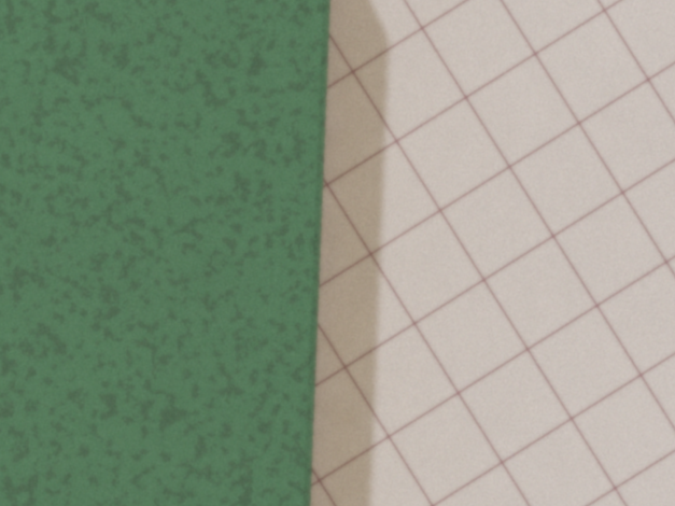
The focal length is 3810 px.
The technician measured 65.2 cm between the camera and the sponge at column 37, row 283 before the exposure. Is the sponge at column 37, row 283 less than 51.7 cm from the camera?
Nope.

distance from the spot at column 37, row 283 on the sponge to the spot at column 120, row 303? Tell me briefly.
1.5 cm

